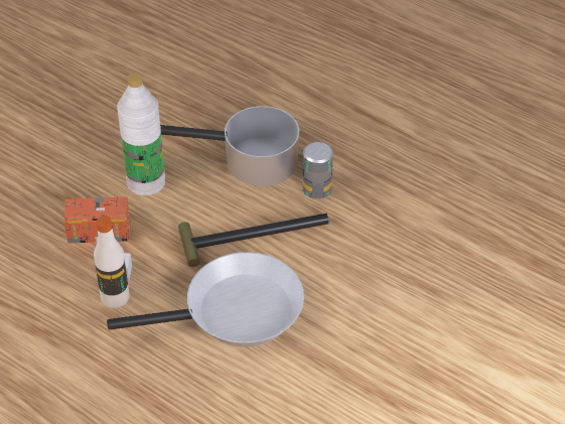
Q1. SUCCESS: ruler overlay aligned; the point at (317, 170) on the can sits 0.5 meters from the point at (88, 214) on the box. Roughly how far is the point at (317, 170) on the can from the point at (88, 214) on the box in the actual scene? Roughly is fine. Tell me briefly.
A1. It comes to 0.5 meters.

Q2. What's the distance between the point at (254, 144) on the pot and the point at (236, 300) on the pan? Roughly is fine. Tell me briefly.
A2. Straight line: 0.5 meters.

